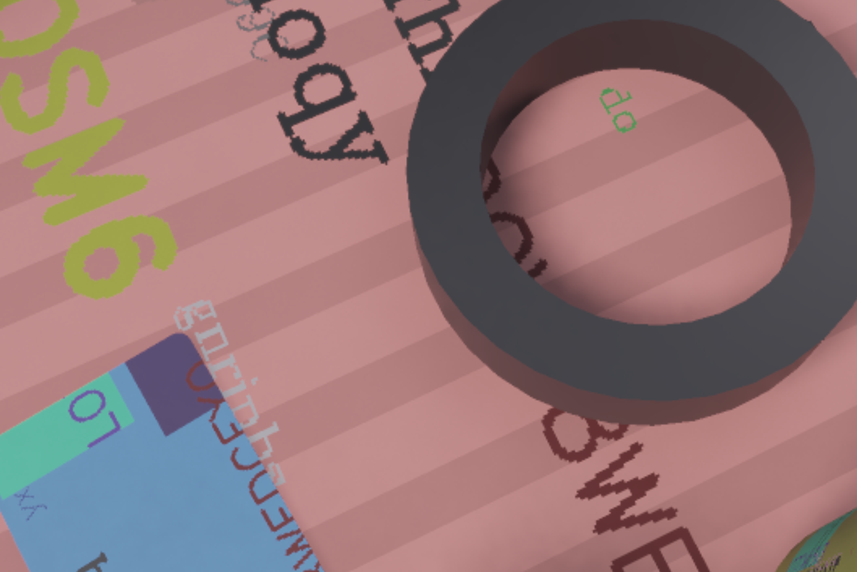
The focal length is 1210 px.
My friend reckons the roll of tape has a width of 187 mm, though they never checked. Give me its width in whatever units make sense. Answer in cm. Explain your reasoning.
Distance ≈ 27.4 cm
Edge pixels: (462, 30), (818, 345)
Size in the image = √((818 − 462)² + (345 − 30)²) = 475 px
Real size = distance × size in the image ÷ focal length = 27.4 × 475 ÷ 1210 = 10.8 cm
